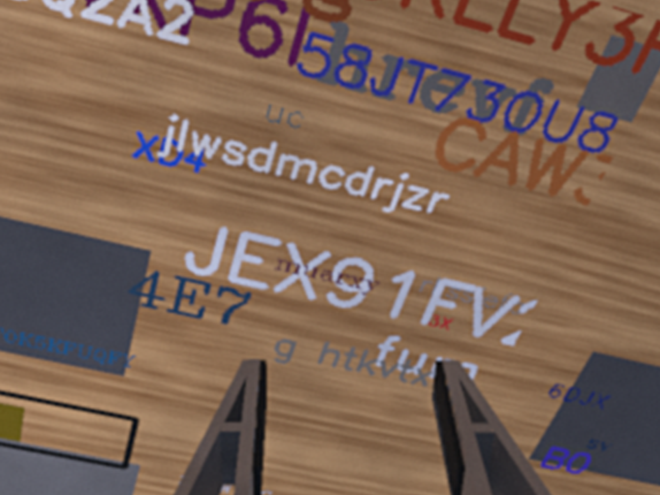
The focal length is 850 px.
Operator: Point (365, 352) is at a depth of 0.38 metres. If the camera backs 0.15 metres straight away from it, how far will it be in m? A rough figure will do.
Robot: 0.53 metres
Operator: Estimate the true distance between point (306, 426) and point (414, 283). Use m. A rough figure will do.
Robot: 0.09 metres
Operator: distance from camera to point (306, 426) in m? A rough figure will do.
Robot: 0.4 metres
